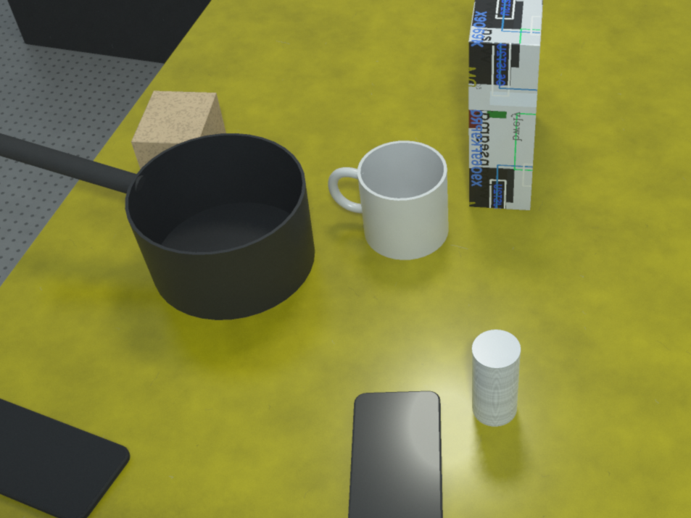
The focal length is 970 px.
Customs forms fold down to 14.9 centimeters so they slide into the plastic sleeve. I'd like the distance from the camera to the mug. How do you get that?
Real size ≈ 9.9 cm
Endpoints: (363, 222), (447, 175)
Size in pixels = √((447 - 363)² + (222 - 175)²) = 96 px
Depth = focal length · real size / size in pixels = 970 · 9.9 / 96 = 100.0 cm
